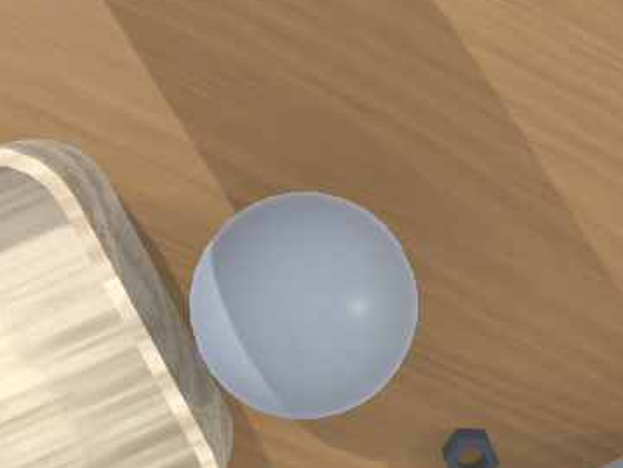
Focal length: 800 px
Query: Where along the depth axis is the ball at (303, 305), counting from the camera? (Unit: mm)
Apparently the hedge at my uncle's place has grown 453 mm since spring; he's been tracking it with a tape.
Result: 151
